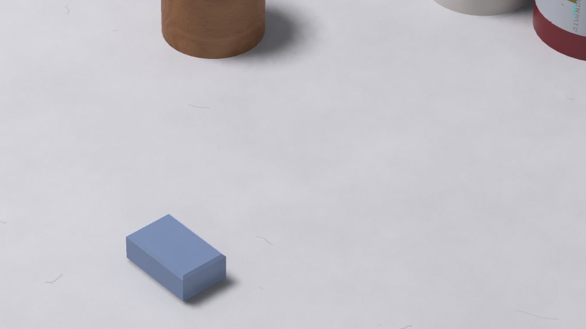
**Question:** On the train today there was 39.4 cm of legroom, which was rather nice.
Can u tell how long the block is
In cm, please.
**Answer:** 4.3 centimeters

